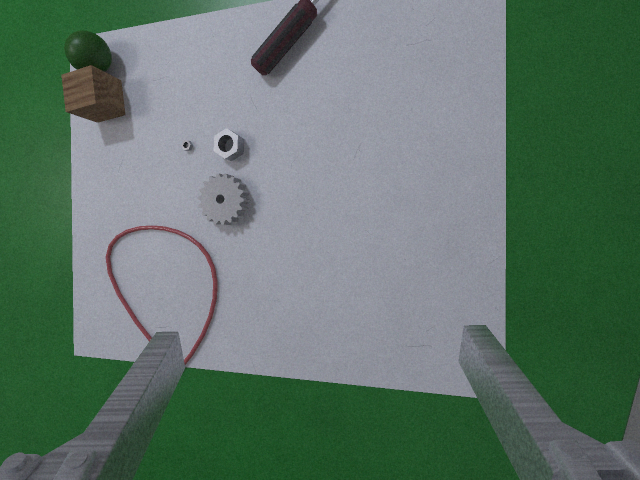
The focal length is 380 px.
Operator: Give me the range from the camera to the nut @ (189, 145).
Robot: 38.7 cm
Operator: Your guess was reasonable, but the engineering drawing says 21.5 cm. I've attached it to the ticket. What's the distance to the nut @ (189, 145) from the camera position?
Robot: 21.5 cm
